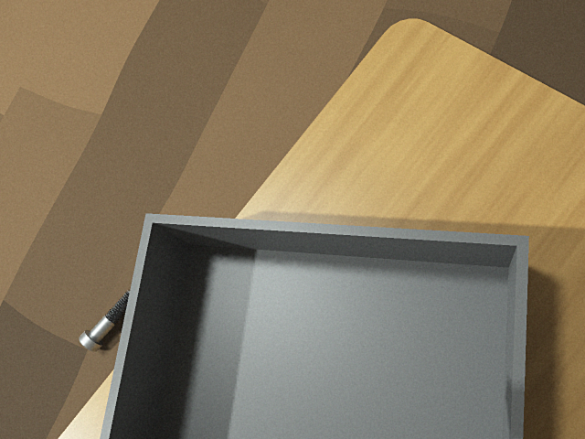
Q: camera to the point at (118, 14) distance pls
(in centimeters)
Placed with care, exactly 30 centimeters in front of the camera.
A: The depth at the point at (118, 14) is 30 centimeters.
